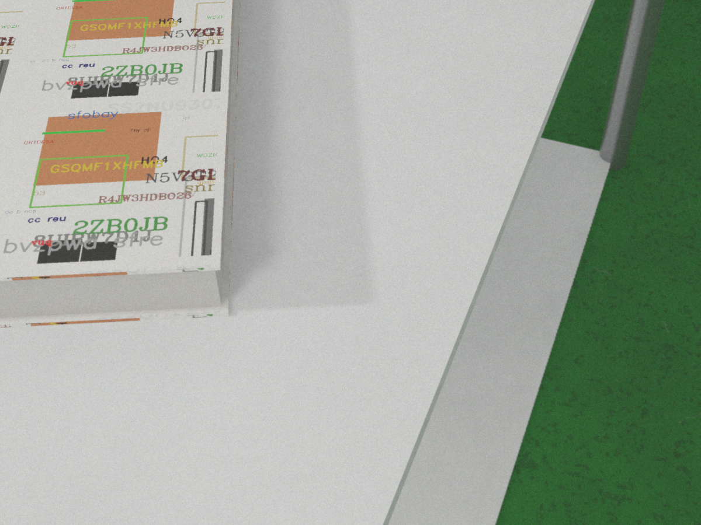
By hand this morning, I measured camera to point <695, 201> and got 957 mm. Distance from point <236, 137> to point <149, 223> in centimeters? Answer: 7.1 cm.
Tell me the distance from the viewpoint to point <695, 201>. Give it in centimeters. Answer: 95.7 cm.
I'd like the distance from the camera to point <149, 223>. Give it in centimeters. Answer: 31.4 cm.
